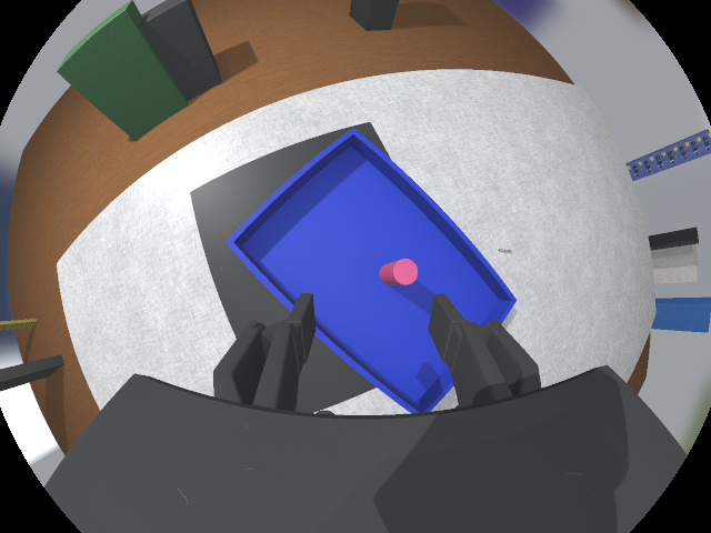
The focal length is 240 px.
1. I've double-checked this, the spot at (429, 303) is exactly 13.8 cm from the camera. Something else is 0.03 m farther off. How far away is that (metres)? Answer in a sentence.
Going by the figure you gave, it's 0.168 m.
